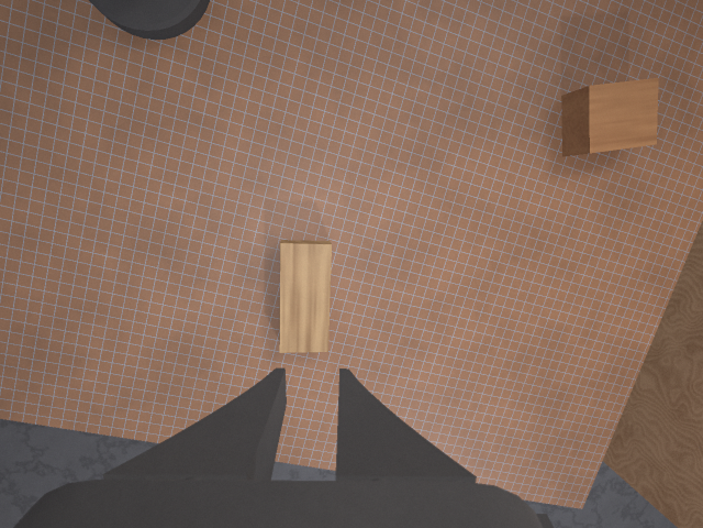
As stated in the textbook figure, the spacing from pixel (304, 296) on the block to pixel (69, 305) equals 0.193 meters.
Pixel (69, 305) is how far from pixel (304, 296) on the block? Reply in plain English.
I get 0.193 meters.
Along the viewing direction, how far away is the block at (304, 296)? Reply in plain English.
It's 0.32 meters away.
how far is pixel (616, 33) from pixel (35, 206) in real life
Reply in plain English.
I get 0.504 meters.
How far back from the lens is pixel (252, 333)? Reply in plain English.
Depth: 0.342 meters.
